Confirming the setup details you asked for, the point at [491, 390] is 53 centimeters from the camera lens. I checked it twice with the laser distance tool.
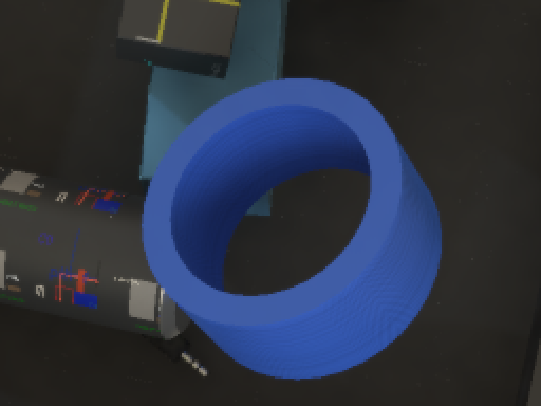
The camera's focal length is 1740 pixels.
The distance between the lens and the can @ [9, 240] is 50 centimeters.
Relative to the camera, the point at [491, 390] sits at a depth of 53 centimeters.
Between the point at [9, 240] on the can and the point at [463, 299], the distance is 14 centimeters.
